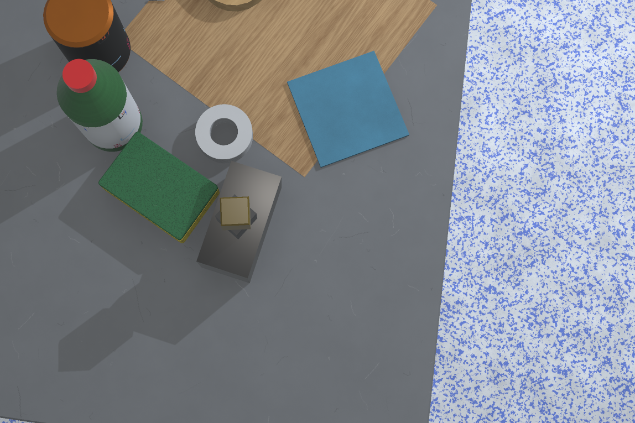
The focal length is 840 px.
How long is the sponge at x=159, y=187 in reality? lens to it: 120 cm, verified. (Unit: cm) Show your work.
Distance = 120.0 cm, as given
Edge pixels: (116, 157), (202, 216)
Size in pixels = √((202 - 116)² + (216 - 157)²) = 104 px
True size = distance · size in pixels / focal length = 120.0 · 104 / 840 = 14.9 cm
